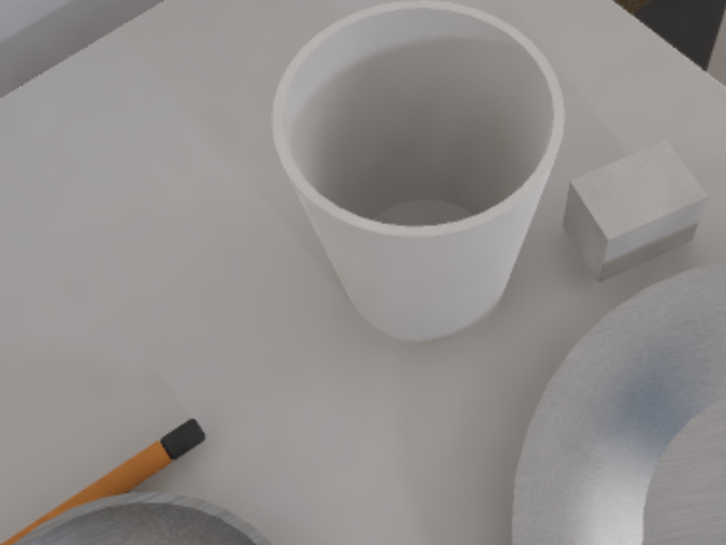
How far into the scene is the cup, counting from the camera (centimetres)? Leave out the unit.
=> 37.6
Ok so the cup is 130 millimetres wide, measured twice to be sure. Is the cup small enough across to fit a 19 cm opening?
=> Yep.
